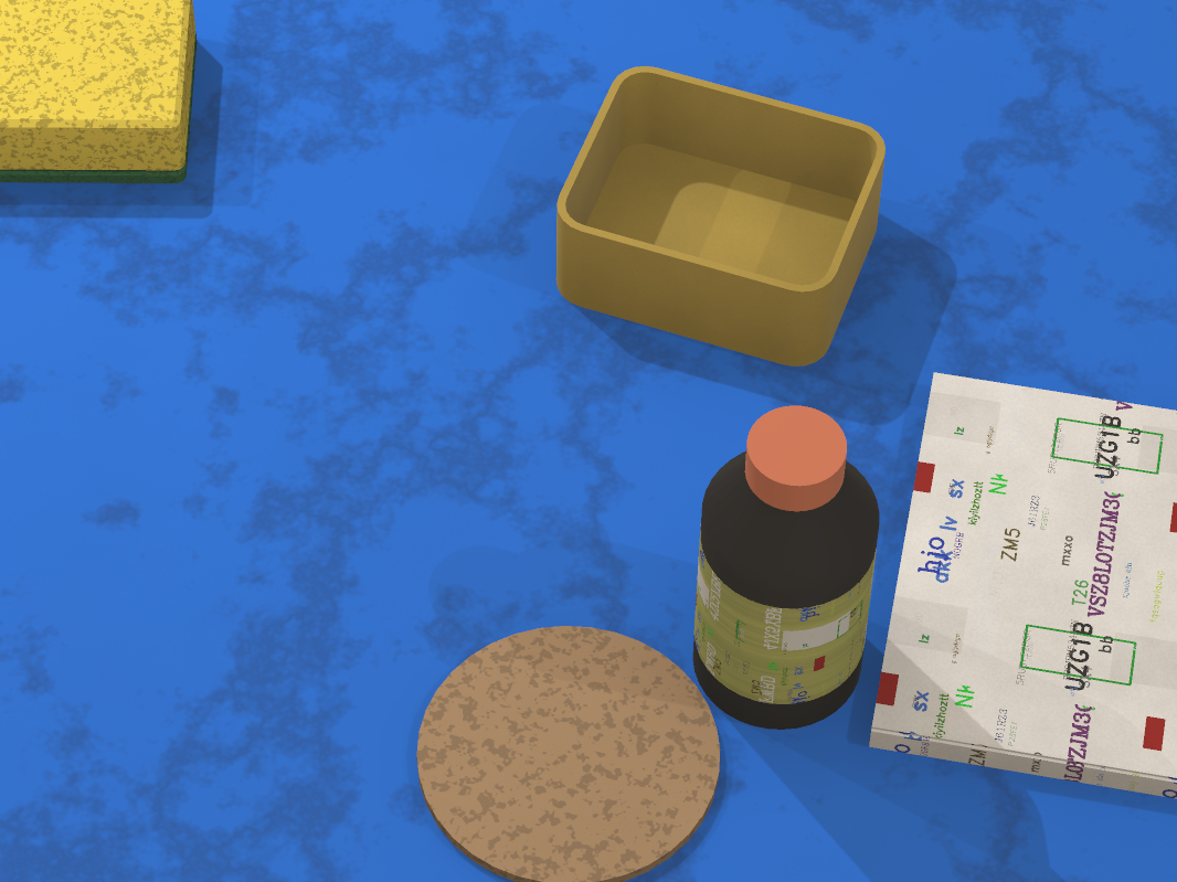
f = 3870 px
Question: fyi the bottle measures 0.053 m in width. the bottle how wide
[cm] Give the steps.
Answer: Physical span ≈ 5.3 cm, as given
No estimate is needed, so the answer is 5.3 cm.
